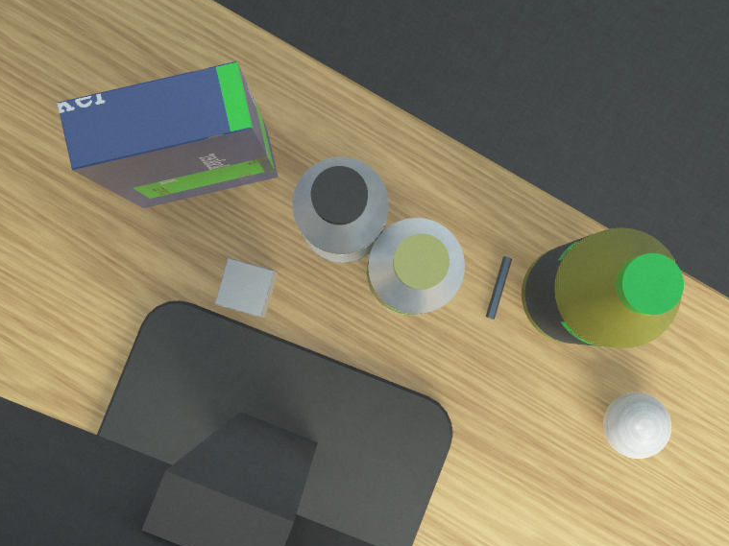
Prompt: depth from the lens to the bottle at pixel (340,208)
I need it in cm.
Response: Close to 54 centimetres.

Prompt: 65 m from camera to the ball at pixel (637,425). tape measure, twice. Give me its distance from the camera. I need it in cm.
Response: 65 m can't be right. It looks like about 65 centimetres.

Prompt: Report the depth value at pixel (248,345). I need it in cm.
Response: Maybe 68.2 centimetres.

